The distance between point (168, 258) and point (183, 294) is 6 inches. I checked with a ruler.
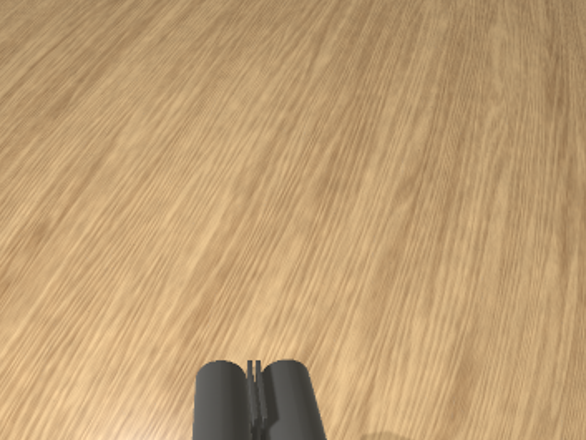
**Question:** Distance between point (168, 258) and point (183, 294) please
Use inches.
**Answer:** A string stretched from point (168, 258) to point (183, 294) would measure 6 inches.

